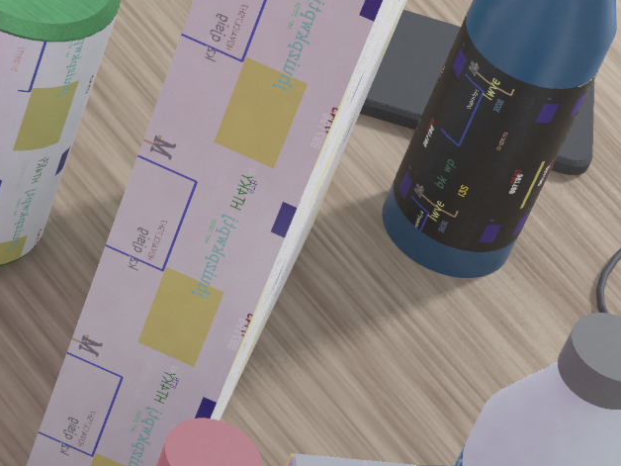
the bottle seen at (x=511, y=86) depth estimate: 45.1 in
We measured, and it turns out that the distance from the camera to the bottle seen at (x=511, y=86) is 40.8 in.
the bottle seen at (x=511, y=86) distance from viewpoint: 40.8 in
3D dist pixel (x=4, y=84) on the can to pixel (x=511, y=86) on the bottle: 7.1 in
